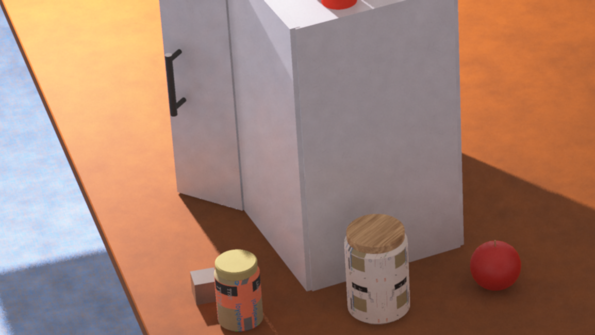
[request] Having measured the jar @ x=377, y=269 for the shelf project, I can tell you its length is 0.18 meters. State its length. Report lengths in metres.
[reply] 0.18 meters.
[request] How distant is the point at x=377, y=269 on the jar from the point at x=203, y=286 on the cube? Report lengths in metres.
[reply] 0.31 meters.
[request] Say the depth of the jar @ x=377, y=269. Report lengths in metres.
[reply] 4.24 meters.
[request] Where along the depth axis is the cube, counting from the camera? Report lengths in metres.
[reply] 4.36 meters.
